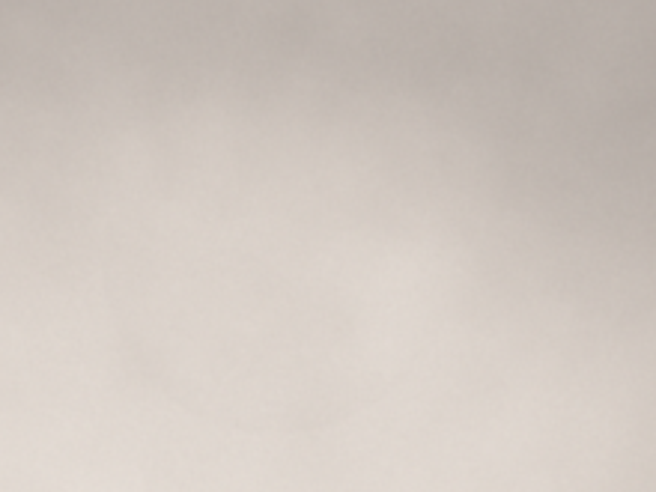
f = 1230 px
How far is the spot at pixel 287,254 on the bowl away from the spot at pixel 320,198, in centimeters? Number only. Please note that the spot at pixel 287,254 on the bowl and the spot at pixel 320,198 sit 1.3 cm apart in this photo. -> 1.3
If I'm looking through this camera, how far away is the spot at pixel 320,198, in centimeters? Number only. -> 24.9
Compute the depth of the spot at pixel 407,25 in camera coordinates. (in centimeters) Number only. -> 25.2
